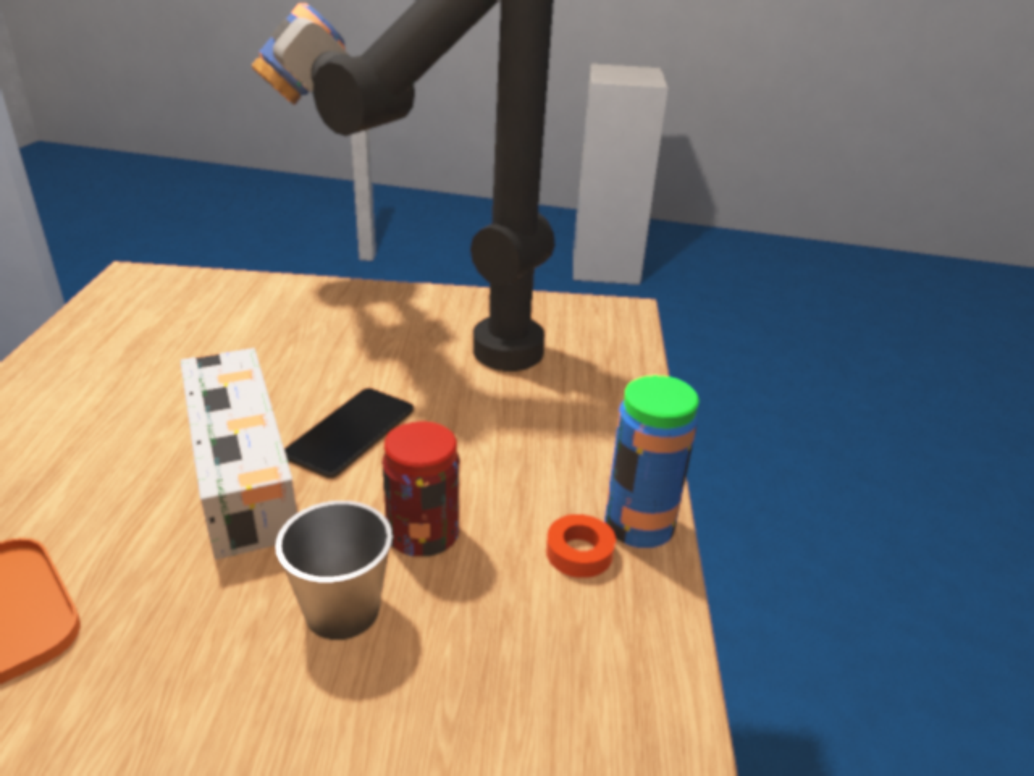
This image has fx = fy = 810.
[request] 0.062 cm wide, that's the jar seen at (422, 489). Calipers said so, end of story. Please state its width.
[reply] I think there's been a mix-up: it looks like 0.062 m, not 0.062 cm.
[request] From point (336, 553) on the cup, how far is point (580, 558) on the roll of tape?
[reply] roughly 0.203 m
